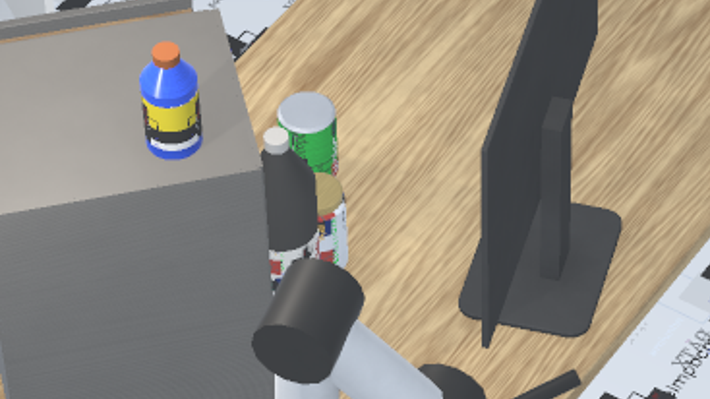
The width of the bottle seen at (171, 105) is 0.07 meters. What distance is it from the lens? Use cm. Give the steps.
Real span = 7.0 cm, as given
Edge pixels: (142, 103), (197, 98)
Span in the image = sqrt((197 - 142)^2 + (103 - 98)^2) = 55 px
Focal length: about 3700 px
Distance from the camera = focal length * real span / span in the image = 3700 * 7.0 / 55 = 470.9 cm
